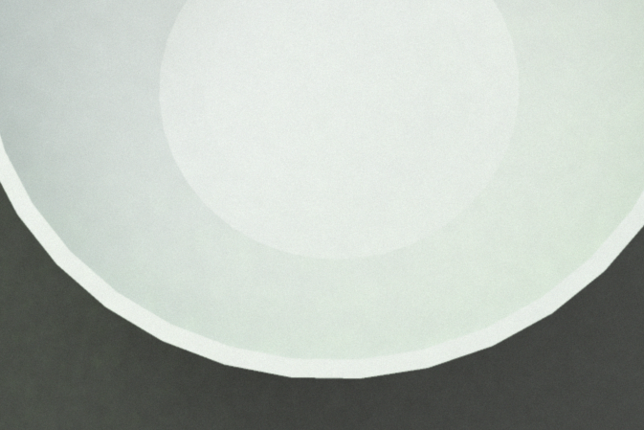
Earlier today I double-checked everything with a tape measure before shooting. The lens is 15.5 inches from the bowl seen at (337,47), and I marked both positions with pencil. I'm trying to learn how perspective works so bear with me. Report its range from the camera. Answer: 15.5 inches.
